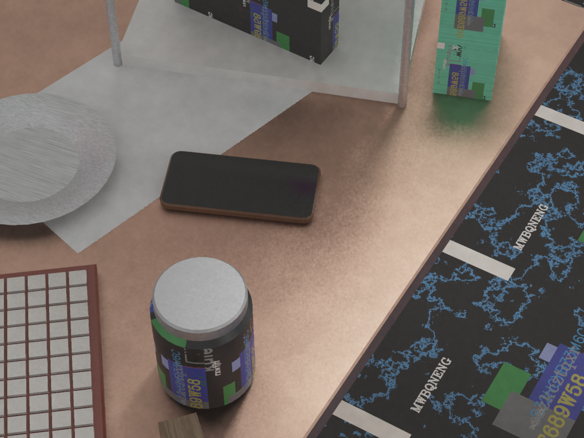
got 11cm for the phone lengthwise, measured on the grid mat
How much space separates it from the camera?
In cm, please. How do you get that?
True span = 11.0 cm (your figure)
Edges: (164, 178), (317, 195)
Span in the image = sqrt((317 - 164)**2 + (195 - 178)**2) = 154 px
Focal length ~ 1400 px
Depth = focal length * true span / span in the image = 1400 * 11.0 / 154 = 100.0 cm
